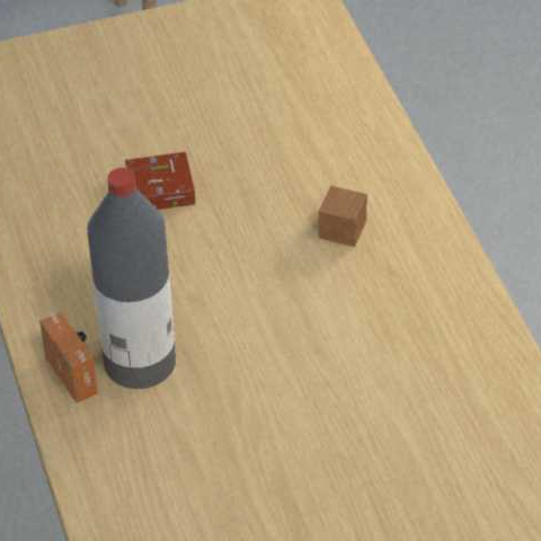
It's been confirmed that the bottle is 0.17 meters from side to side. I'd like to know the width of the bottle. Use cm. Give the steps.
True span: about 17.0 cm (as stated)
No estimate is needed, so the answer is 17.0 cm.
